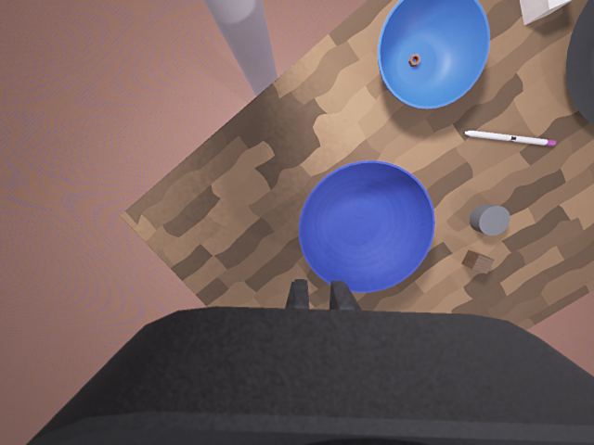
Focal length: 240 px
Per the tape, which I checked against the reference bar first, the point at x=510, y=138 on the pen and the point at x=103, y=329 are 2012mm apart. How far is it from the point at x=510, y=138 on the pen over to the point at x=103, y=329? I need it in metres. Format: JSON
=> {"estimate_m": 2.012}
